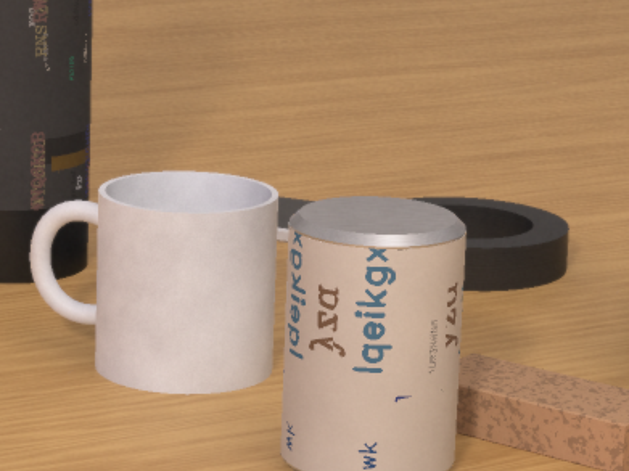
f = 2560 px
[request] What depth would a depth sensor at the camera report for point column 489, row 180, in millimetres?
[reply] around 1625mm
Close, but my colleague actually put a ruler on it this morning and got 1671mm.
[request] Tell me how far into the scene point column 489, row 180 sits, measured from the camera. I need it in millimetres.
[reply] 1671mm
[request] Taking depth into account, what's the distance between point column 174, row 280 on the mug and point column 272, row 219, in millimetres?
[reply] around 59mm
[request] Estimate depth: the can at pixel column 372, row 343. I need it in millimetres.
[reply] around 1074mm
